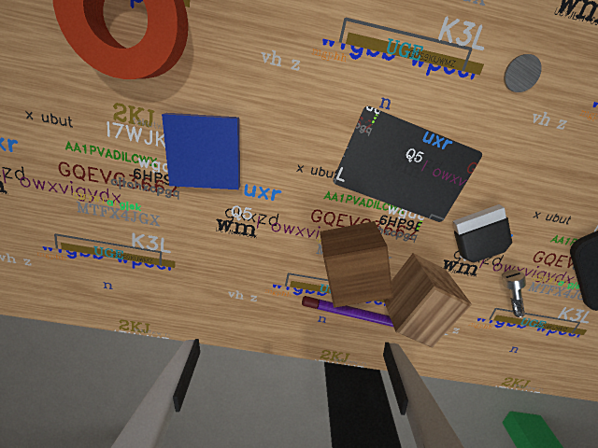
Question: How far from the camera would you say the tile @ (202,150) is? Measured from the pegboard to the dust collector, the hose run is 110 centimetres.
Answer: ~21 centimetres

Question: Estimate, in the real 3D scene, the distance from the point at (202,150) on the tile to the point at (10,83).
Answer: ~11.9 centimetres

